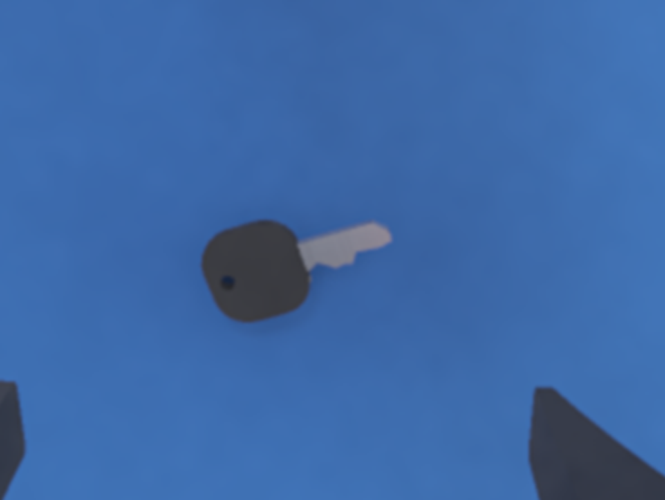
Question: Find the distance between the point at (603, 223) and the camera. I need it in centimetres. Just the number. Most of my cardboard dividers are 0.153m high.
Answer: 21.9

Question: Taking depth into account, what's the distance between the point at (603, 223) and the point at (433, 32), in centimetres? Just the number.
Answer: 6.1

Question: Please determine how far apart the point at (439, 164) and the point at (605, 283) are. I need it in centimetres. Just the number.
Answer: 5.1

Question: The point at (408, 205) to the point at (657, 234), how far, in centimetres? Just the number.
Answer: 5.9

